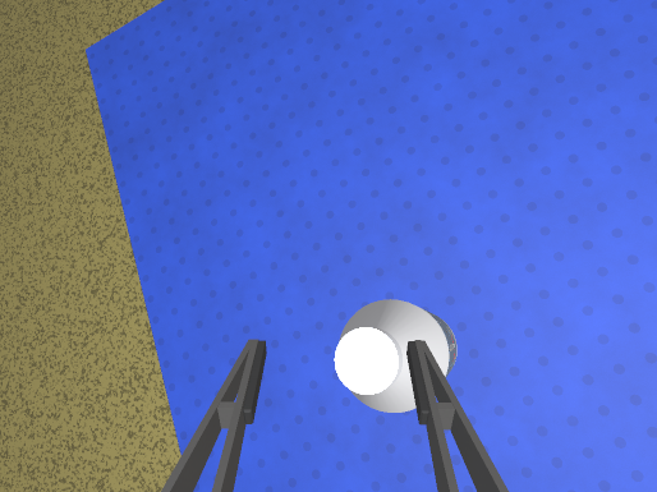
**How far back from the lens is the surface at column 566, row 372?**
357 millimeters

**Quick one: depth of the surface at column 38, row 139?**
1890 millimeters

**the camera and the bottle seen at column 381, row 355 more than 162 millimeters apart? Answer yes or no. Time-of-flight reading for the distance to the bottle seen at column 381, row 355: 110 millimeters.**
No

